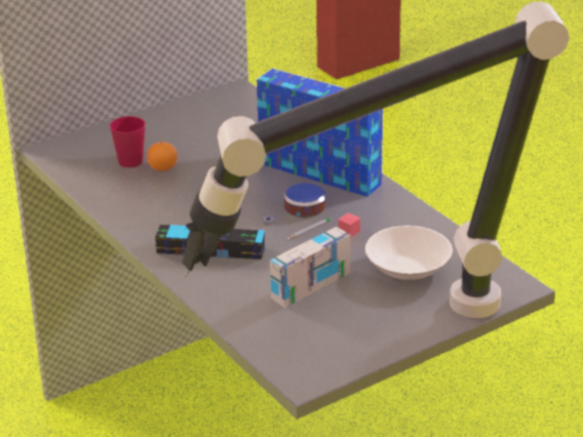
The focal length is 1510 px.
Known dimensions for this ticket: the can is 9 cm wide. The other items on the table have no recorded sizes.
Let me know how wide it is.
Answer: 9 cm wide.
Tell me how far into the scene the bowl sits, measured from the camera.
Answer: 318 cm from the camera.
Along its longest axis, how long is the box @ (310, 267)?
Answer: 19 cm.
